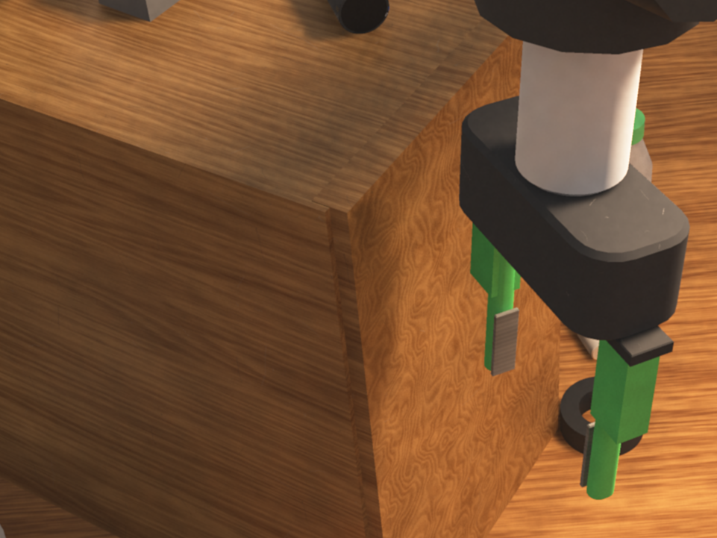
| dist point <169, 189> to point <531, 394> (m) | 0.332 |
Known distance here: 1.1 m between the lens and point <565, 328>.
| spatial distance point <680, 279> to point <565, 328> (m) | 0.529 |
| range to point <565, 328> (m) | 1.1 |
